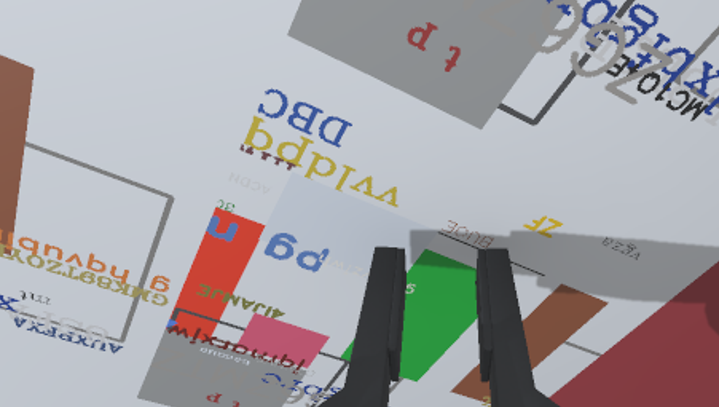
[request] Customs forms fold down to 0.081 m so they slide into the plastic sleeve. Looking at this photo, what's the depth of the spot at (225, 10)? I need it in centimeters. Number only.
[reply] 10.2
